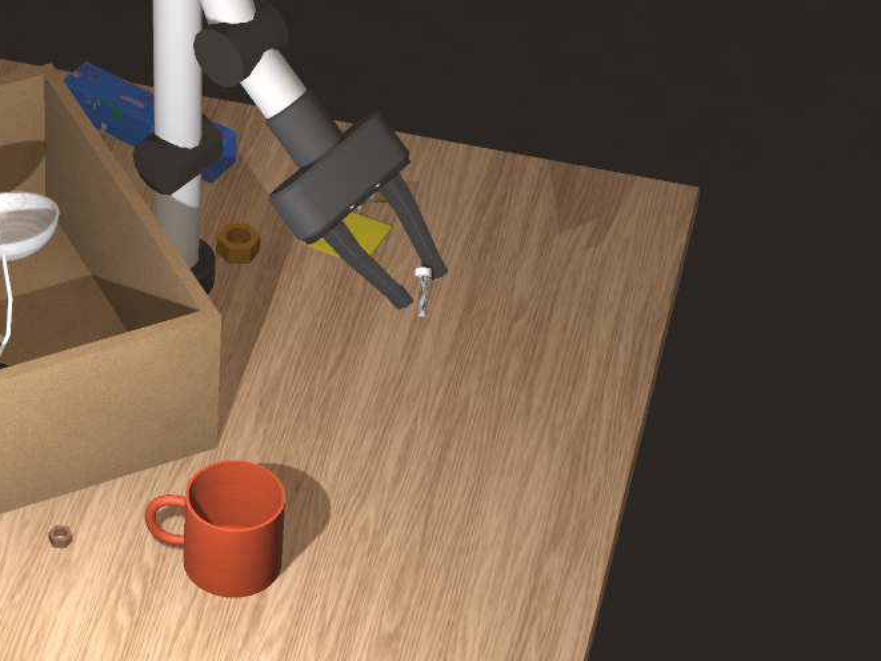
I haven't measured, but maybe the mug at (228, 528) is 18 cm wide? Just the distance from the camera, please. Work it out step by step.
Actual size ≈ 10.8 cm
Opposite edges: (184, 559), (285, 496)
Size in pixels = √((285 - 184)² + (559 - 496)²) = 119 px
Focal length ≈ 3520 px
Depth = focal length · actual size / size in pixels = 3520 · 10.8 / 119 = 319.5 cm
